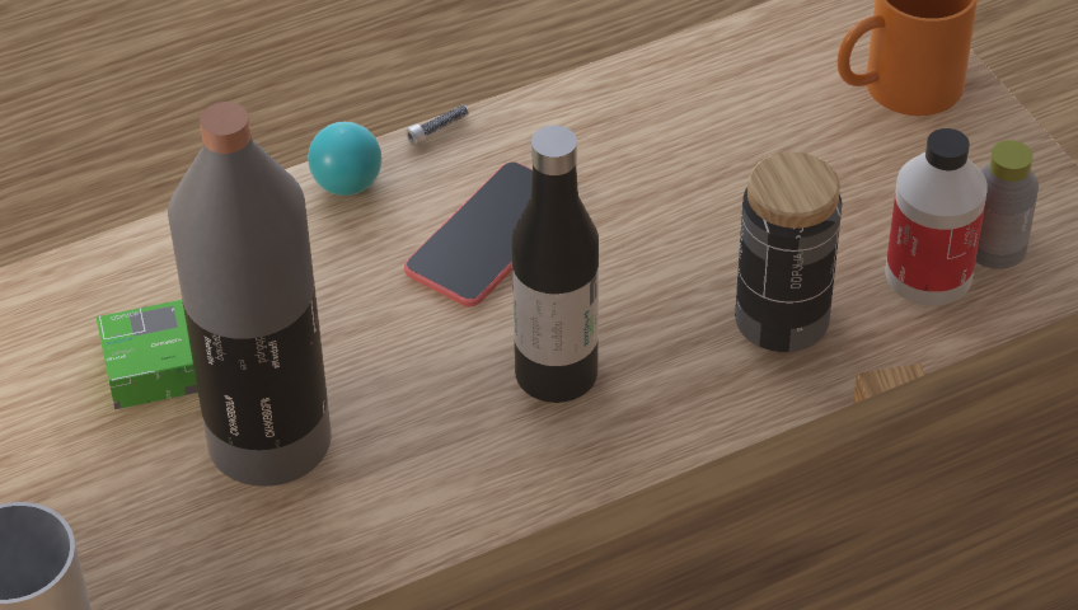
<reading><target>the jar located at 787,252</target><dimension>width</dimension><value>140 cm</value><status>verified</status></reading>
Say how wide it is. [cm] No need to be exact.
Roughly 7 cm. The 140 cm figure must have the wrong number or unit.
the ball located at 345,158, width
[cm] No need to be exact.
5 cm
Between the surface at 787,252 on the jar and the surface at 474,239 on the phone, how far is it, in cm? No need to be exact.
27 cm
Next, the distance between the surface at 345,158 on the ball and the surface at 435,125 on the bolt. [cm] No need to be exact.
11 cm
